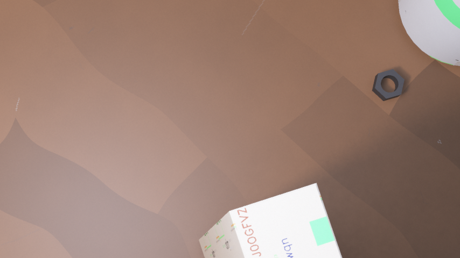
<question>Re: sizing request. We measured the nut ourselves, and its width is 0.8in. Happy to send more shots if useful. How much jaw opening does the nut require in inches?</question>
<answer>0.8</answer>
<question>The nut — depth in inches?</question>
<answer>33.2</answer>
